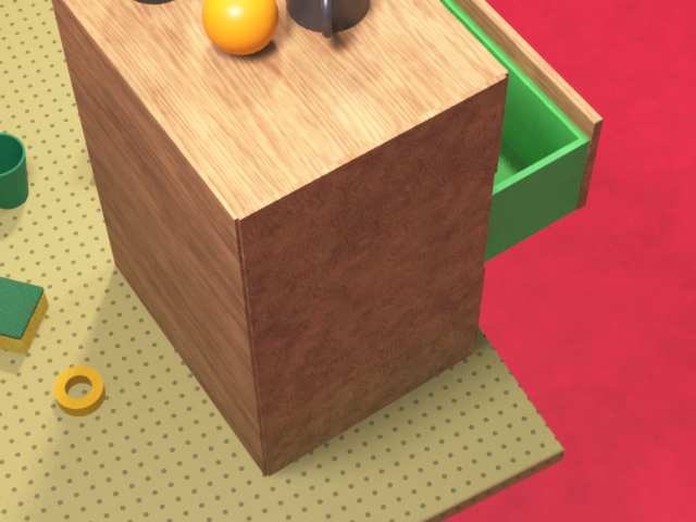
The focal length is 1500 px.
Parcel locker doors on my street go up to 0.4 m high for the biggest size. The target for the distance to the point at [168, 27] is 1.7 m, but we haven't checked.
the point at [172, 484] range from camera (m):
1.7
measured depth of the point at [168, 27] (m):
1.4
